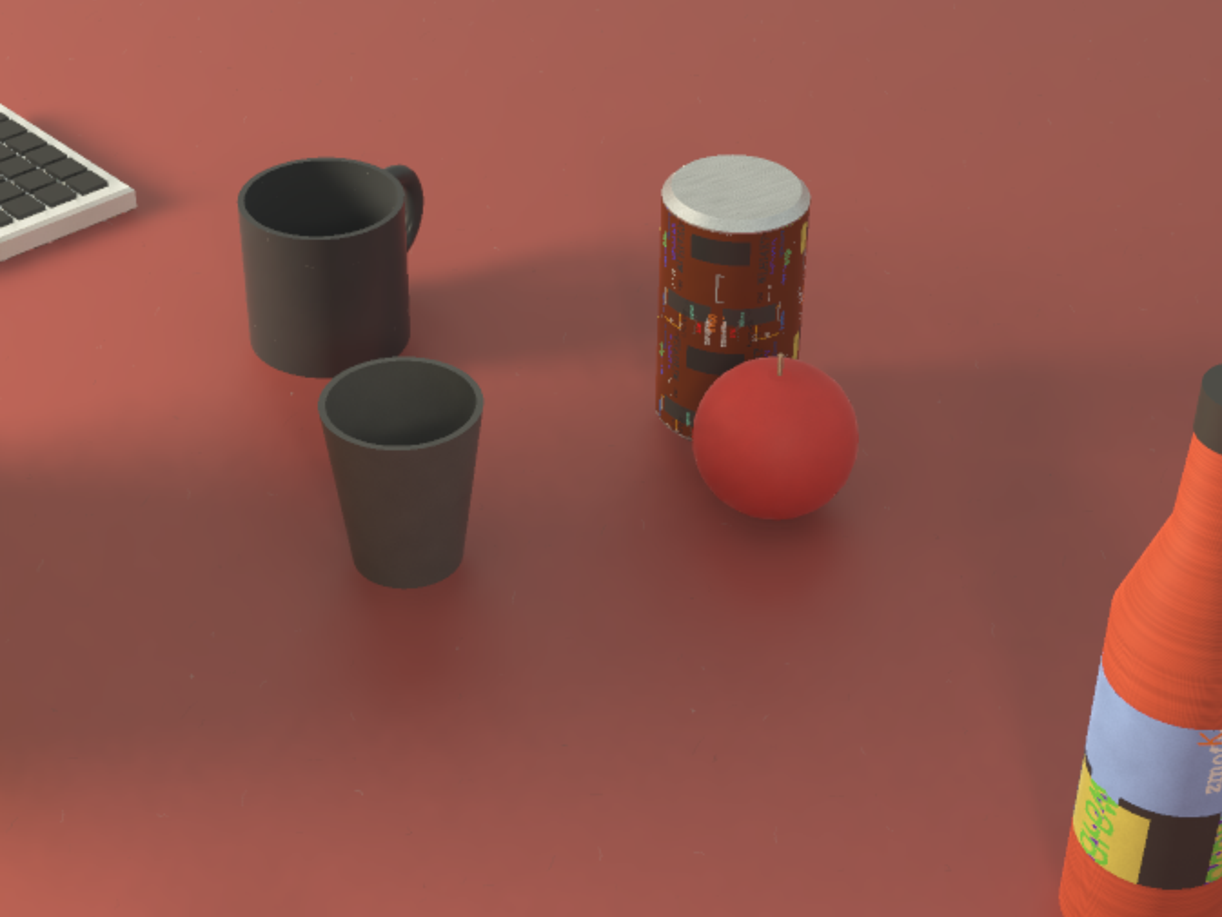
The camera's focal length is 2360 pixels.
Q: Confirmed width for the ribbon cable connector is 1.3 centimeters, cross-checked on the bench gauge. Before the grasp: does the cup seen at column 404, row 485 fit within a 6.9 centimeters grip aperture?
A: Yes
